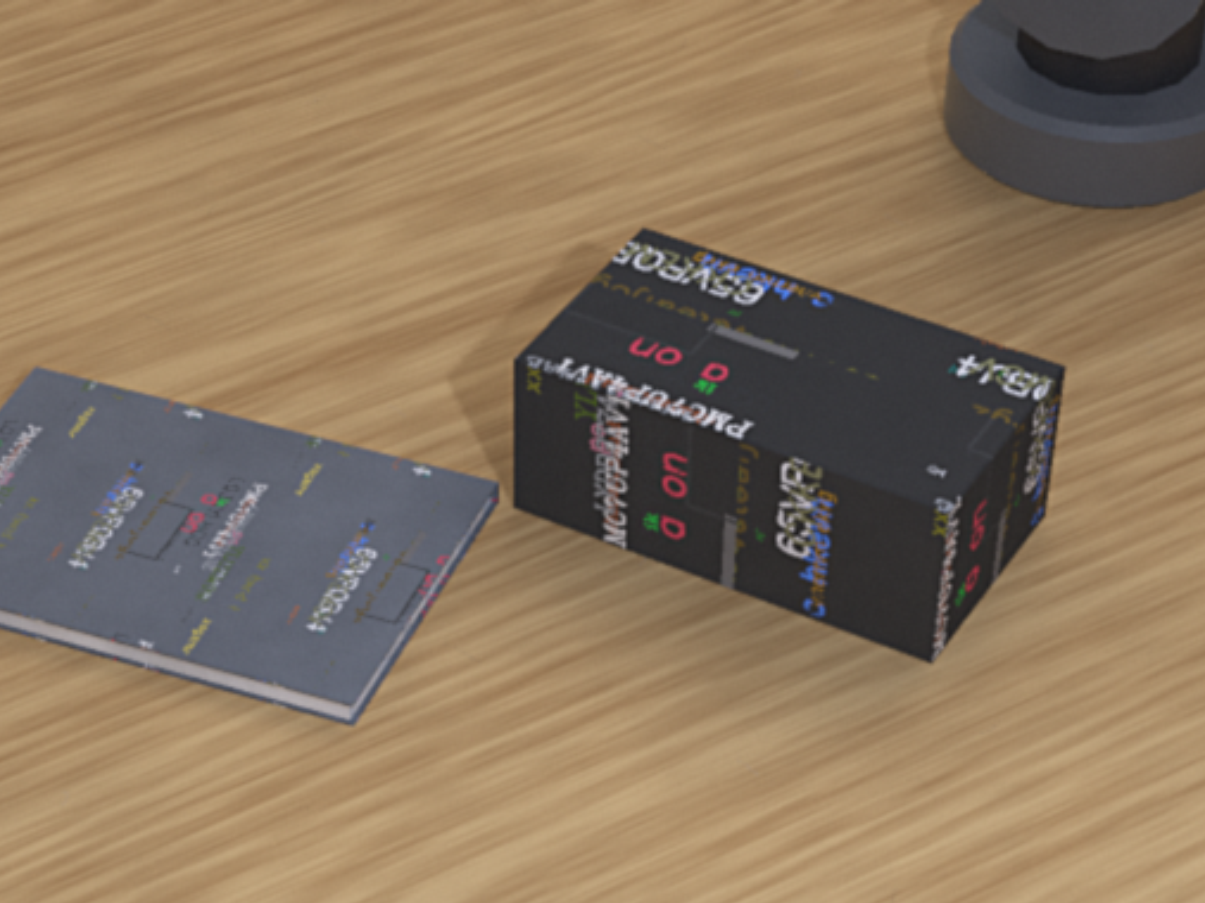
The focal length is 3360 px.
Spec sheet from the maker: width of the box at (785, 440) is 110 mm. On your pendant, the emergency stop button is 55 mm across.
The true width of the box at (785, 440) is 110 mm.
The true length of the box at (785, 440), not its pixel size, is 186 mm.
